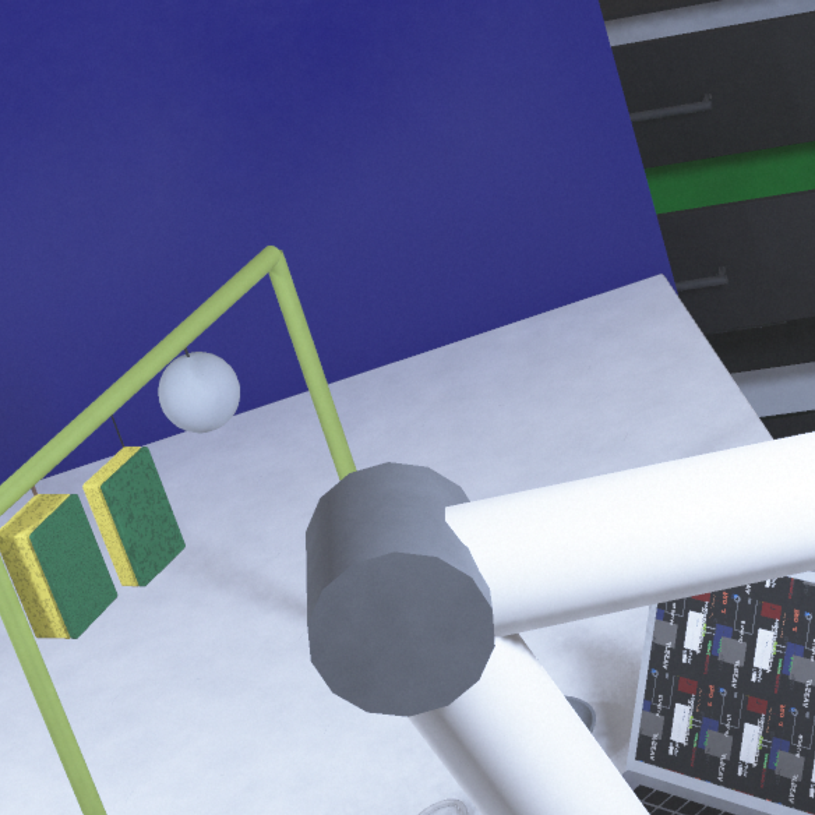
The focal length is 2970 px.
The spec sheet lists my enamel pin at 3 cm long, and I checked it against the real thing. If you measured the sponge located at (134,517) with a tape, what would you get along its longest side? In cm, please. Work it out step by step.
Depth ≈ 234.5 cm
Edges: (111, 458), (157, 573)
Size in pixels = √((157 − 111)² + (573 − 458)²) = 124 px
Actual size = depth × size in pixels ÷ focal length = 234.5 × 124 ÷ 2970 = 9.8 cm
